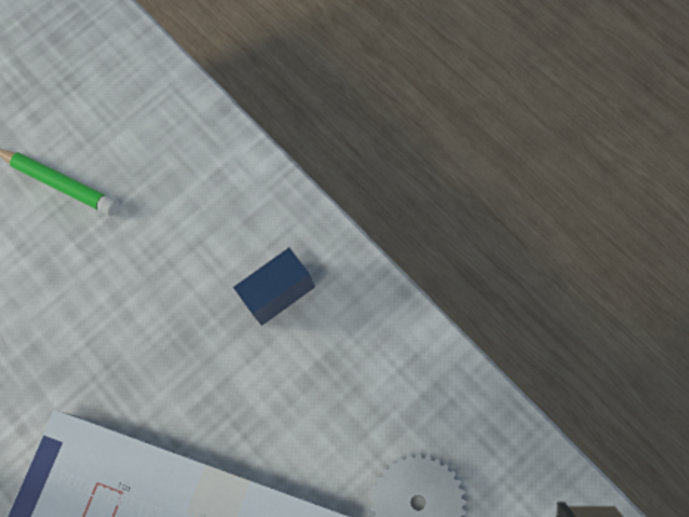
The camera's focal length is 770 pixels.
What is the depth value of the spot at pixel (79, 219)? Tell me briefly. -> 436 mm, roughly.
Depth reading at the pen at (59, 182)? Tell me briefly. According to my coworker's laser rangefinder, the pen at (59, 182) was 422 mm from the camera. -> 422 mm.
